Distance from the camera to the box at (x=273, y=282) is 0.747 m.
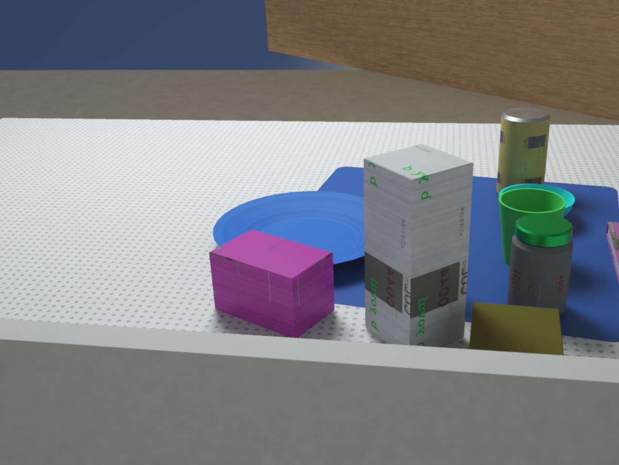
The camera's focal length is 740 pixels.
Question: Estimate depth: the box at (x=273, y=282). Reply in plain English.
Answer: The depth of the box at (x=273, y=282) is 0.747 m.

